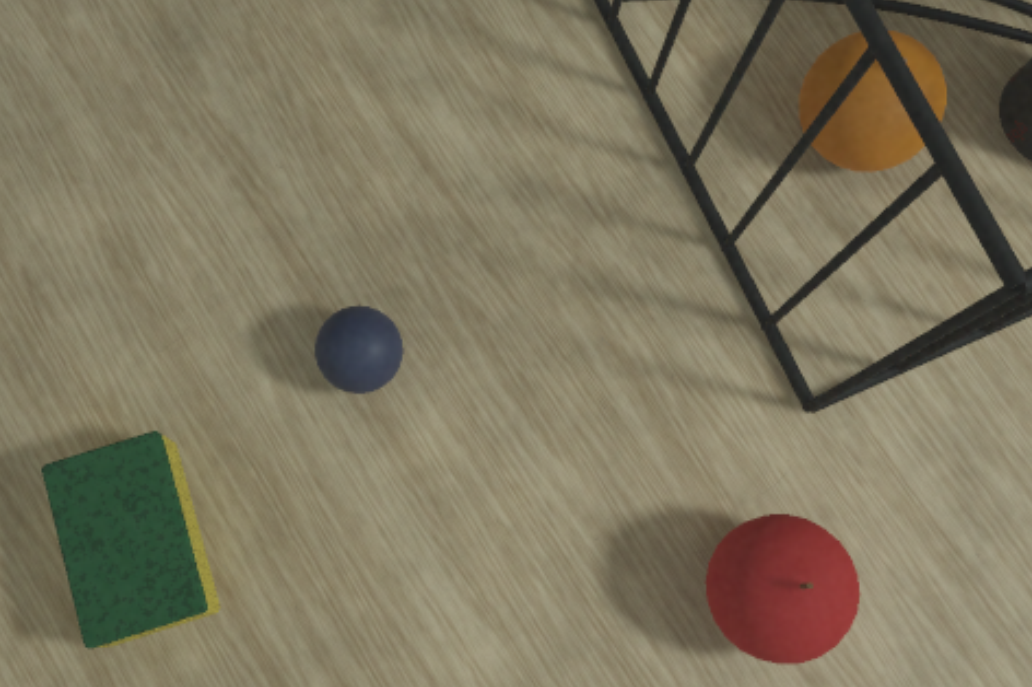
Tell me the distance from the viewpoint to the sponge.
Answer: About 0.507m from the camera.
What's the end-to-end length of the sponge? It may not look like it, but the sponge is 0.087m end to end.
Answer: 0.087m end to end.
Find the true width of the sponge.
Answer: 0.06m
